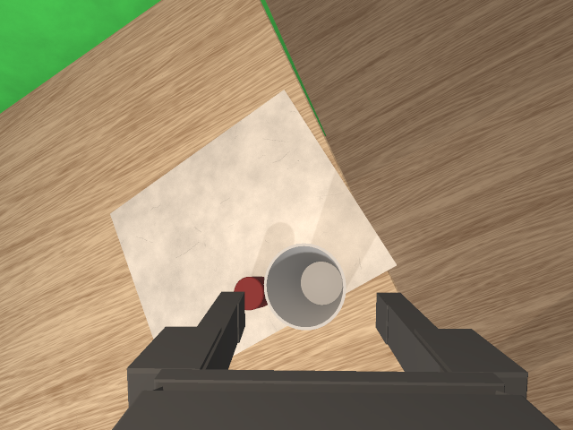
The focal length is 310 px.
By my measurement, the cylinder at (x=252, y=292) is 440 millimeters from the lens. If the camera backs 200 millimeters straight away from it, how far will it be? Going by the figure you gave, it's 640 millimeters.
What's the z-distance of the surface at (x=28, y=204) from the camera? 680 millimeters from the camera.
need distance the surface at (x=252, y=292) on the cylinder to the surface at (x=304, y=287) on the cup Straight line: 77 millimeters.
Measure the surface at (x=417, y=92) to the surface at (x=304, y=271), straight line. It comes to 1254 millimeters.
